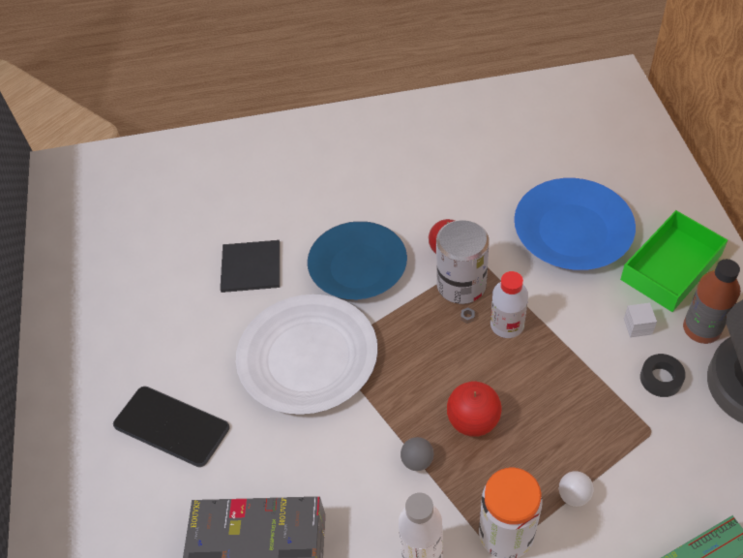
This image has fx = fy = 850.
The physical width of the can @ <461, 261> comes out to 70mm.
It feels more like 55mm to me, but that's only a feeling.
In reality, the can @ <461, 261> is 70mm wide.
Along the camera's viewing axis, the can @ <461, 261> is 1169mm out.
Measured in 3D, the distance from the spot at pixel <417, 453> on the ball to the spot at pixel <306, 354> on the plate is 237mm.
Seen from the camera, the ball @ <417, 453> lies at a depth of 1069mm.
